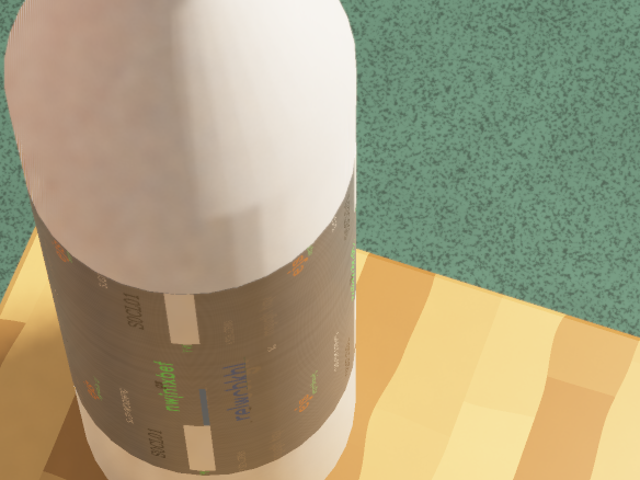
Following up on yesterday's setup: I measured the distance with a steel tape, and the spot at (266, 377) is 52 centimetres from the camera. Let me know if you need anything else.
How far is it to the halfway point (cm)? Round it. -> 26 centimetres.
